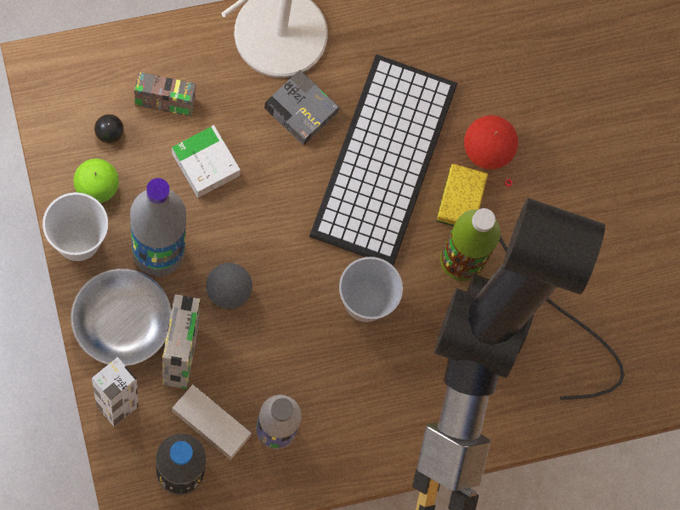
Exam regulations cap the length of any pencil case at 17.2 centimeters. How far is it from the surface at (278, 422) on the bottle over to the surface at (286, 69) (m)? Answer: about 0.57 m
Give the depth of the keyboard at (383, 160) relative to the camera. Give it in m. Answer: about 2.94 m
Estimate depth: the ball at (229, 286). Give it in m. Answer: about 2.82 m
